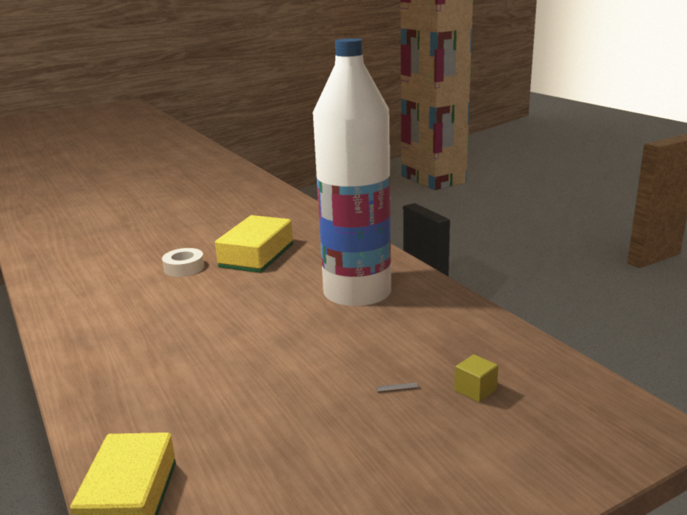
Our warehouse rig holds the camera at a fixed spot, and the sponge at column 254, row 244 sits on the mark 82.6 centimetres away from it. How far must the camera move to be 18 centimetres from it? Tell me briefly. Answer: That would be 64.6 centimetres.
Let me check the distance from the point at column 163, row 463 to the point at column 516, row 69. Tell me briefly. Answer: It comes to 453.5 centimetres.
